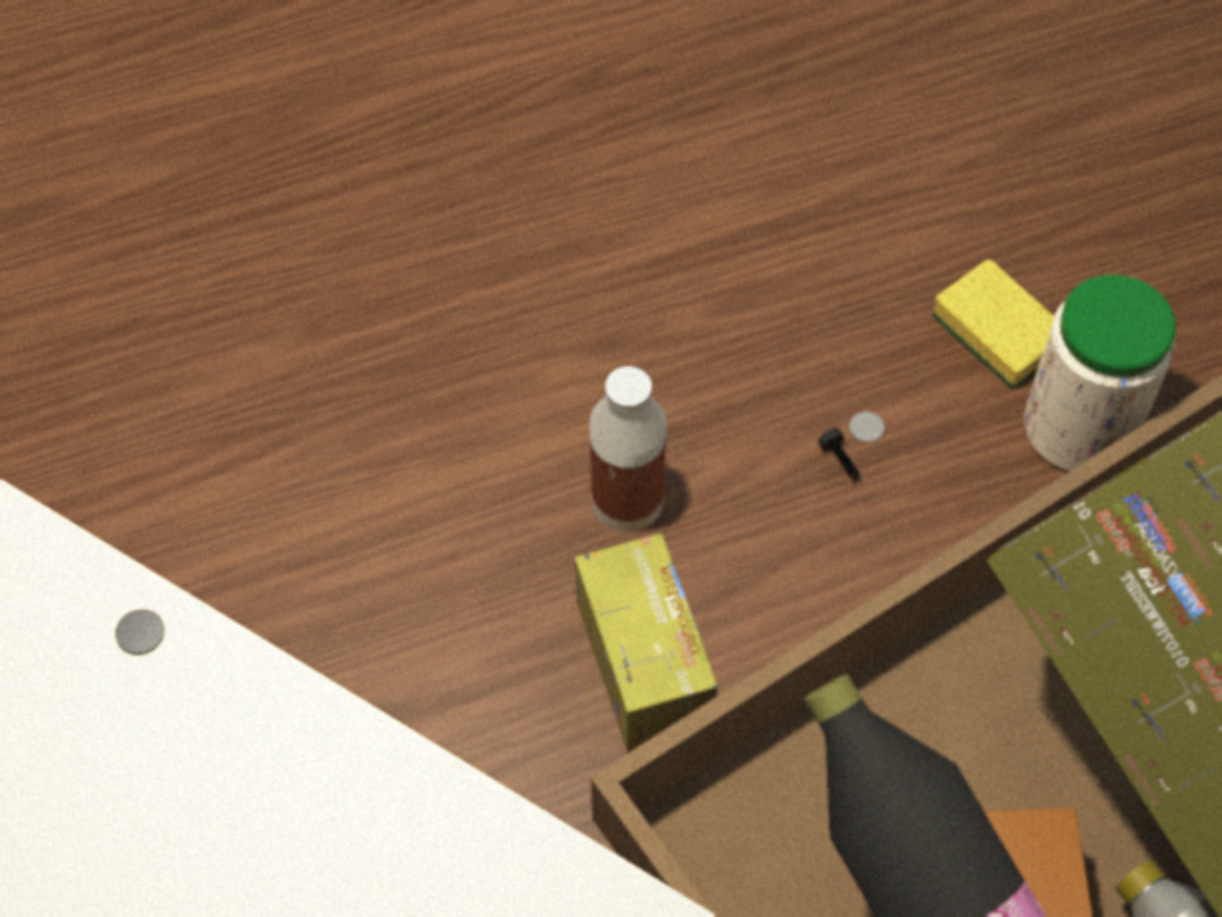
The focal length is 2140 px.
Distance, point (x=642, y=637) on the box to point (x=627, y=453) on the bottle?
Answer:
0.12 m
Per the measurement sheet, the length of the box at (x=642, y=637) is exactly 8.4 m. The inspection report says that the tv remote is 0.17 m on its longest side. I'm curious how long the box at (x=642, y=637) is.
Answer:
It looks closer to 0.13 m, so I'd double-check that 8.4 m.
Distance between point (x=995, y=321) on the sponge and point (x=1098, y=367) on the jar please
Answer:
0.16 m
